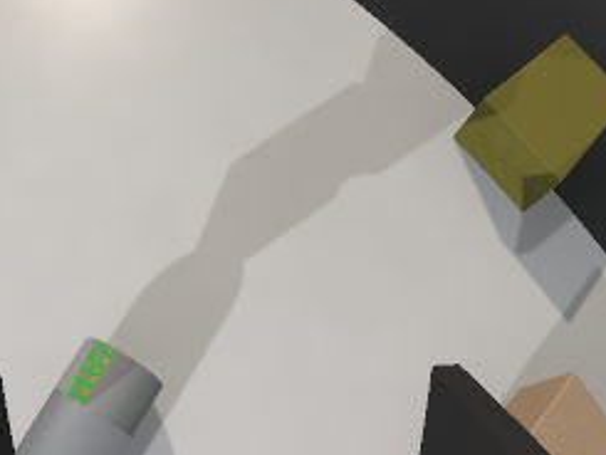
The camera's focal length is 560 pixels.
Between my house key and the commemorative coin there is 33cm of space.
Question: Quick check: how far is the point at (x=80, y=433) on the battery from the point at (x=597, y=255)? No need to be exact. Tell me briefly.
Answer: Approximately 22cm.

